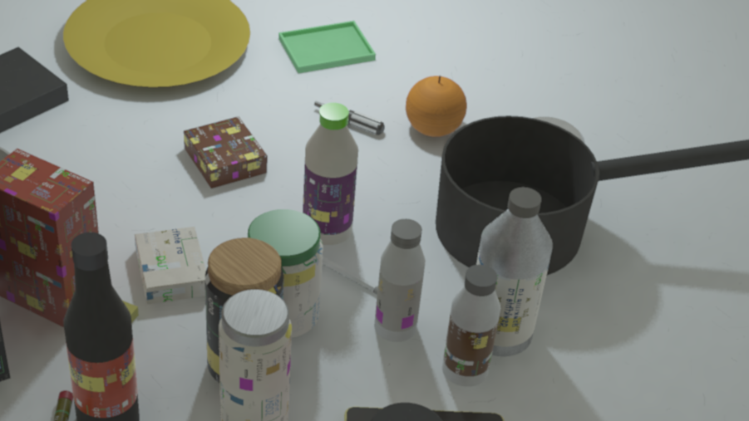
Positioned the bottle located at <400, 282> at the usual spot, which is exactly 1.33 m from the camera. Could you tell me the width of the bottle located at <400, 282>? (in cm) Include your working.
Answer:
Depth ≈ 133.0 cm (from the question)
Edges: (379, 277), (422, 282)
Apparent size = √((422 − 379)² + (282 − 277)²) = 43 px
Focal length ≈ 1340 px
True size = depth × apparent size ÷ focal length = 133.0 × 43 ÷ 1340 = 4.3 cm
